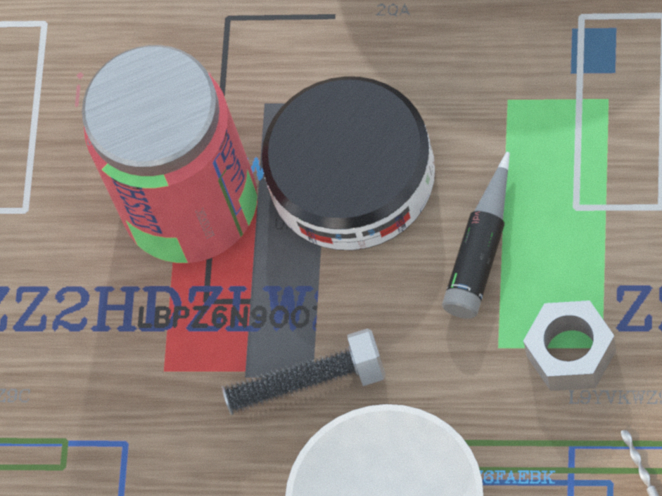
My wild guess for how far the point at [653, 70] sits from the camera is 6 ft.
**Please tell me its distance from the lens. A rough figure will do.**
The point at [653, 70] sits about 5 ft away.

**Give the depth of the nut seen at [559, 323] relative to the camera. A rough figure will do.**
It's 5 ft away.

